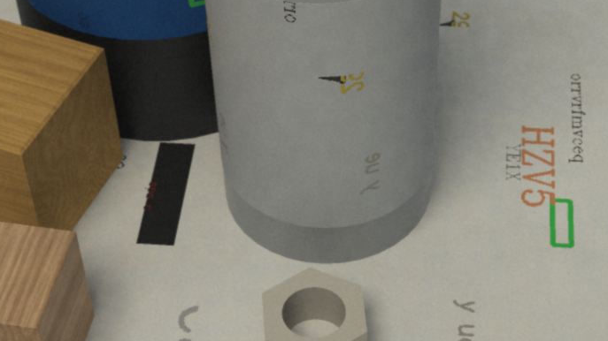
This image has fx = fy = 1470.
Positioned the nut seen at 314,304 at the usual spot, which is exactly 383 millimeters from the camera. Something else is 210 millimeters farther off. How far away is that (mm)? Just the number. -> 593
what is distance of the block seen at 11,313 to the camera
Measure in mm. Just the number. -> 348
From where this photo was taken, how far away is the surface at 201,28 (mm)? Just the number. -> 406
